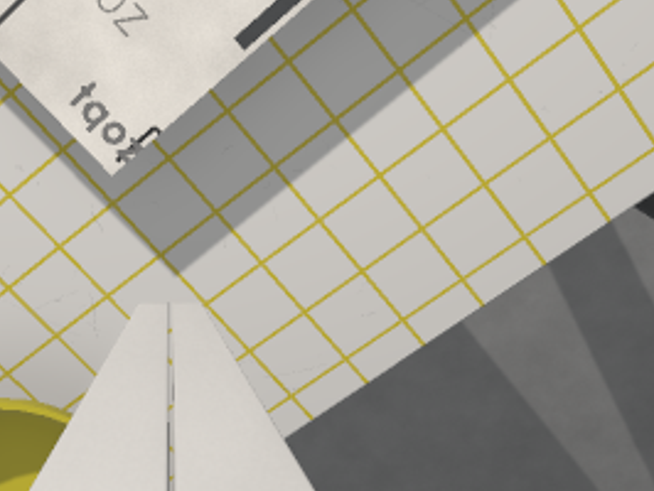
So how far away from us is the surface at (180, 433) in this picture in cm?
about 11.6 centimetres

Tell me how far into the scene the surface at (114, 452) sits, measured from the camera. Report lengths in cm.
about 11.2 centimetres

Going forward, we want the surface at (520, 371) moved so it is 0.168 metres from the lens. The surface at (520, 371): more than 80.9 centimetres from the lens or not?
yep

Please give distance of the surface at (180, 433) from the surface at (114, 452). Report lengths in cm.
about 1 centimetre

